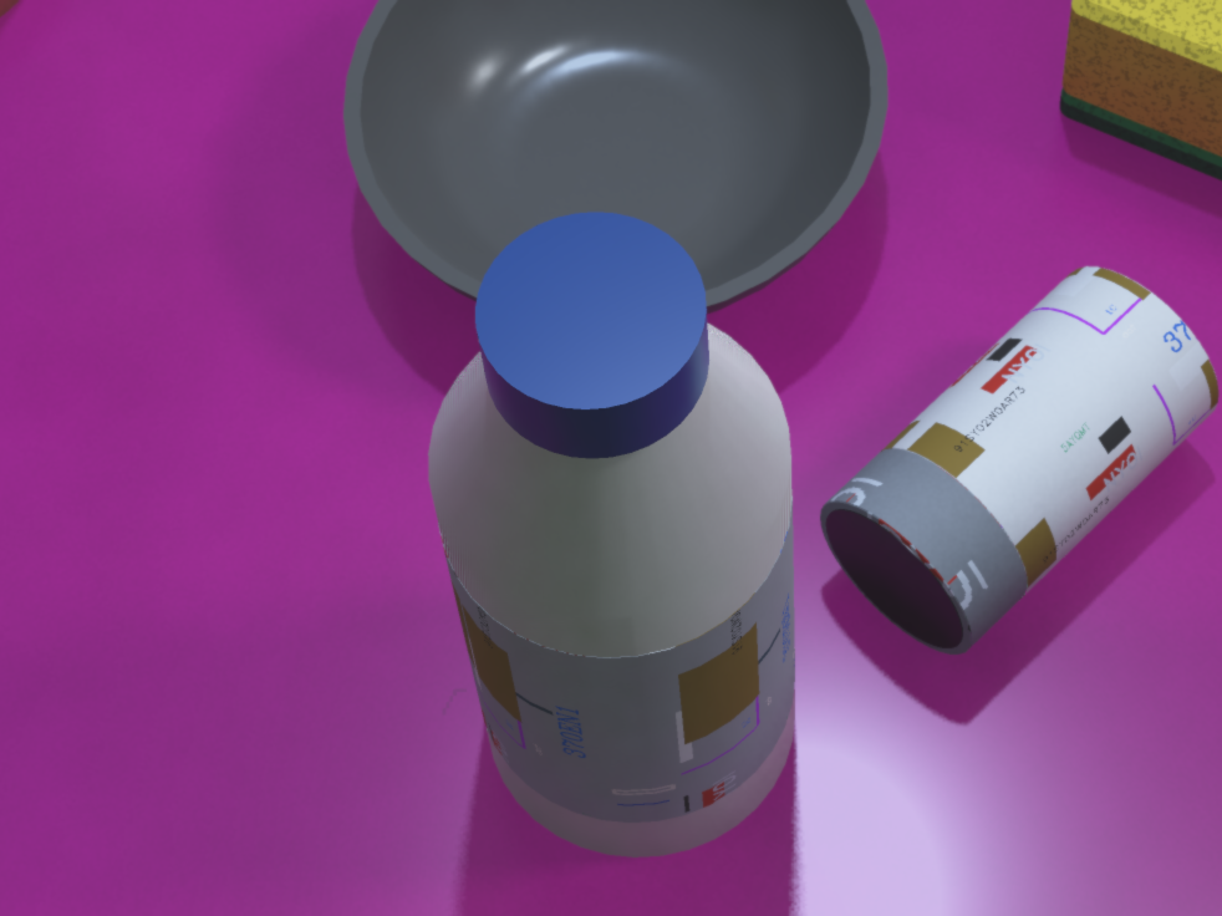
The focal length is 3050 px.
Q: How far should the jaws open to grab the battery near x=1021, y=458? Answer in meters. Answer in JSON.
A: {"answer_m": 0.032}
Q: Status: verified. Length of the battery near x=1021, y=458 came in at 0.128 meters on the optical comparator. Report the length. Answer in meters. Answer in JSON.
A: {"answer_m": 0.128}
